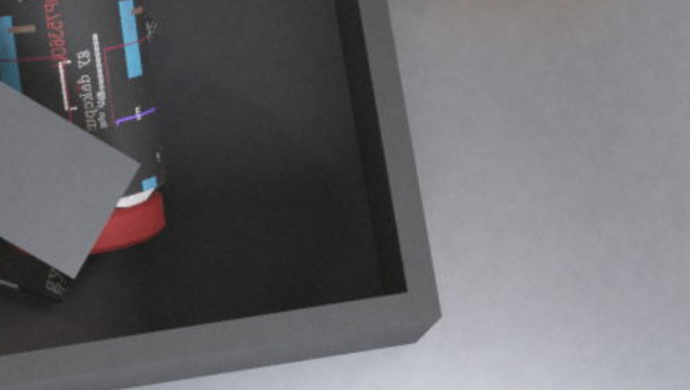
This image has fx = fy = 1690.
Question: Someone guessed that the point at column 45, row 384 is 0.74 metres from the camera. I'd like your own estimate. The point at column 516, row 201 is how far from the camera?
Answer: 0.717 metres

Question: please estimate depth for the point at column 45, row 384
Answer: 0.604 metres

